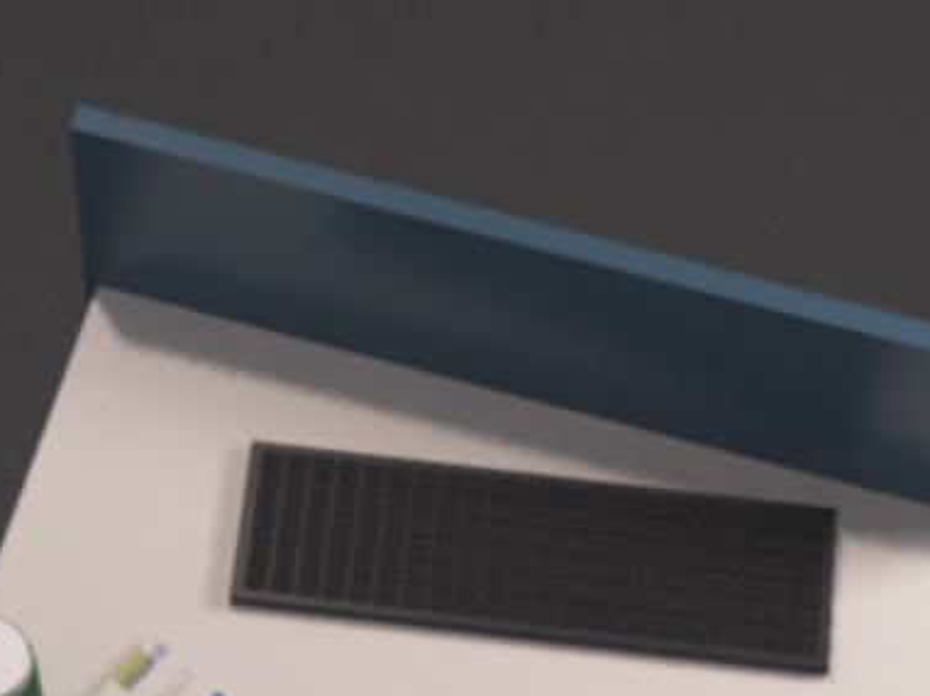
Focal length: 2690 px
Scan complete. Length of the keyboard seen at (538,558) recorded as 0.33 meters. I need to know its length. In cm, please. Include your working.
Physical size = 33.0 cm (given)
There's nothing to calculate: the length is 33.0 cm.
